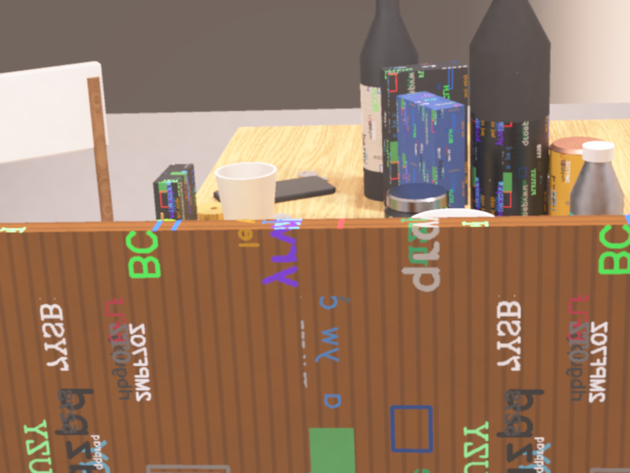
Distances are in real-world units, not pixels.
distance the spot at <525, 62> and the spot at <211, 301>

0.633 m

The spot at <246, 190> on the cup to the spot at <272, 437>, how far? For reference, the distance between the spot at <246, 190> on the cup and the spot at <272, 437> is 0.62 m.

0.62 m

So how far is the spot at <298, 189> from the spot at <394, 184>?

0.156 m

